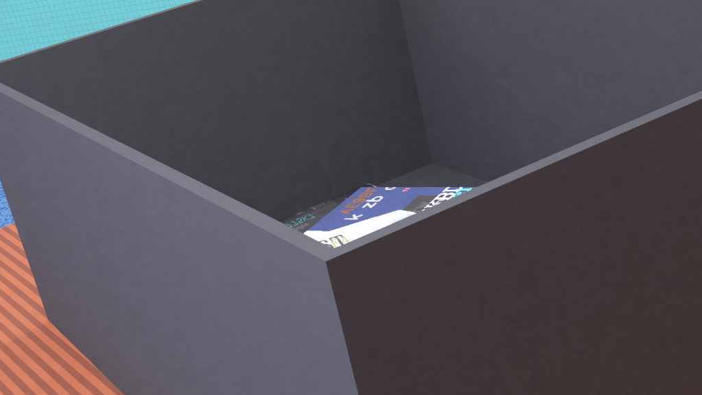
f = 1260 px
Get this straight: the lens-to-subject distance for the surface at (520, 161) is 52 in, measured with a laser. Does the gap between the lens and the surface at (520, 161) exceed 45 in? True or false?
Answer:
True
